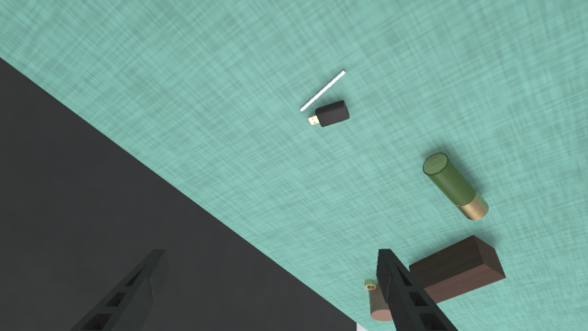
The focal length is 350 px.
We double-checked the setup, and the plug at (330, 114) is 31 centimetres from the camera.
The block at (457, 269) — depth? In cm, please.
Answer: 42.4
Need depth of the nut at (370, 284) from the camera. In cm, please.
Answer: 51.8
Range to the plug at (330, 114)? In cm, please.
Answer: 31
